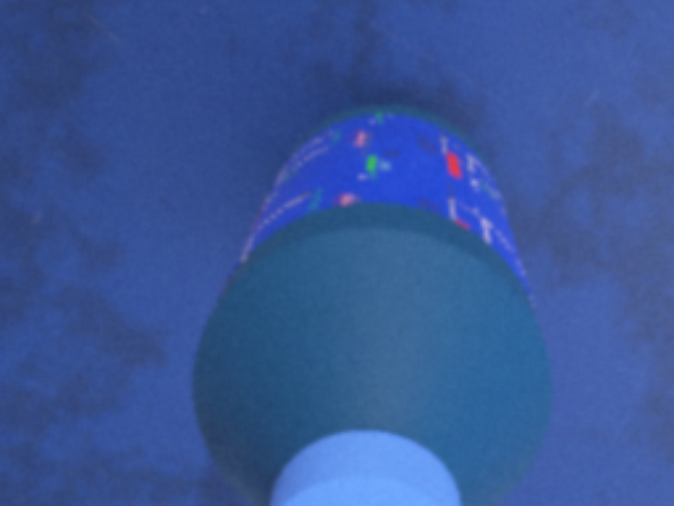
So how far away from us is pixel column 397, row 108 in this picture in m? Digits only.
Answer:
0.283
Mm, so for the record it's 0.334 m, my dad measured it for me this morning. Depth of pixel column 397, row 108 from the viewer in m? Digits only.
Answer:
0.334
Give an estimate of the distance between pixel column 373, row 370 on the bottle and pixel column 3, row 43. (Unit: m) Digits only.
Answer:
0.214
